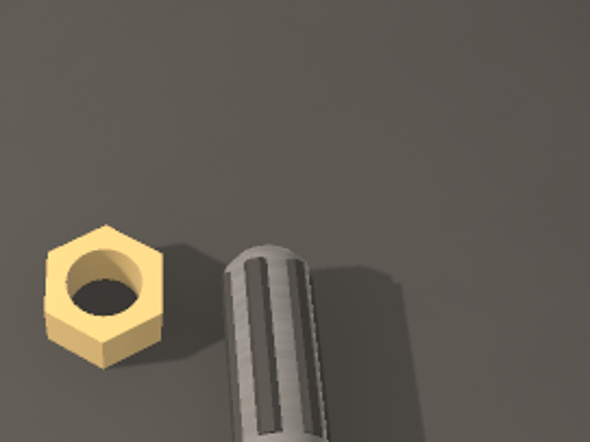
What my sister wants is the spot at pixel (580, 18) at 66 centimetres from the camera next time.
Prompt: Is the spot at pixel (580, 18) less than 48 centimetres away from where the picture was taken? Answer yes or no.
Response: Yes.

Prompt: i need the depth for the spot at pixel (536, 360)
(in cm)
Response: 28 centimetres.

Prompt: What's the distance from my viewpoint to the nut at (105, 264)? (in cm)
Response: 27 centimetres.

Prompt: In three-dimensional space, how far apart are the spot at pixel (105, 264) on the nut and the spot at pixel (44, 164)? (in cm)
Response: 4 centimetres.

